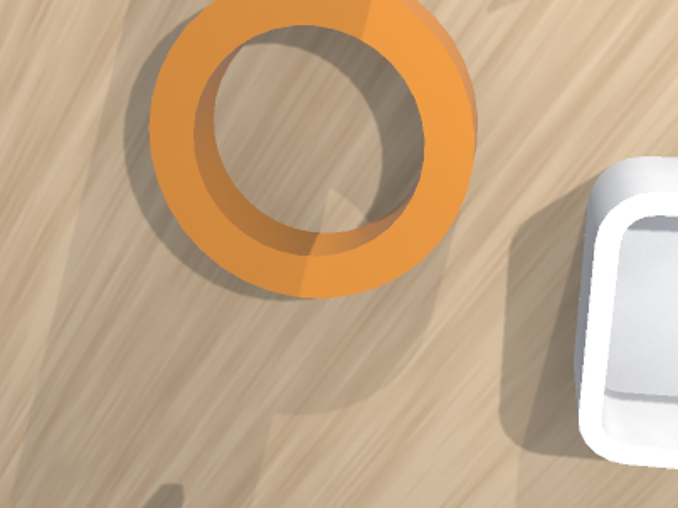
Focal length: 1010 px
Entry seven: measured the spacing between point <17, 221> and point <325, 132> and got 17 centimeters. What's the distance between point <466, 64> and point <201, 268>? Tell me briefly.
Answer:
The direct distance between point <466, 64> and point <201, 268> works out to 16.4 centimeters.
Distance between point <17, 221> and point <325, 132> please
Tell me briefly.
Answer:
The 3D distance between point <17, 221> and point <325, 132> comes to 17 centimeters.
